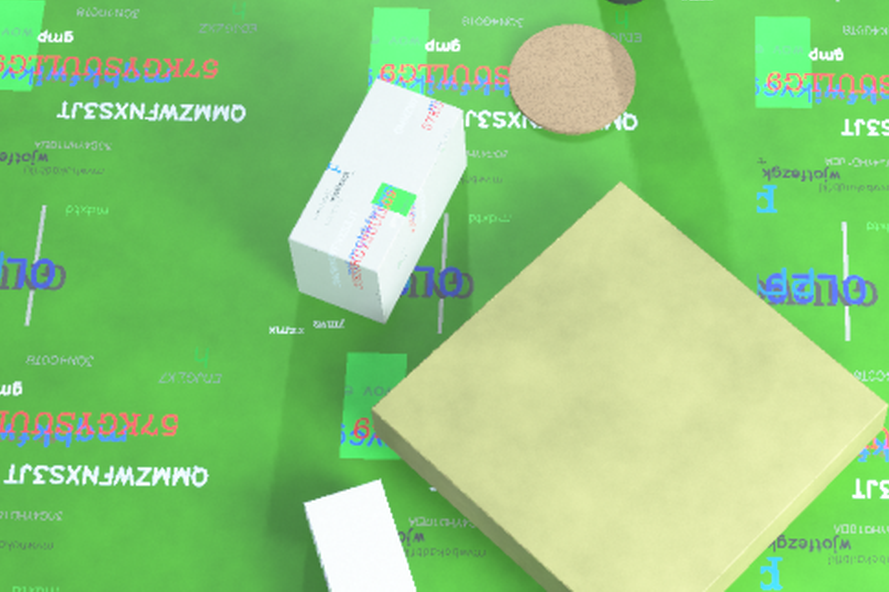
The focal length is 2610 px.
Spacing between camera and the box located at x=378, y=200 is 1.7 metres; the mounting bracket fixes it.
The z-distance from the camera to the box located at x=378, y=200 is 1.7 metres.
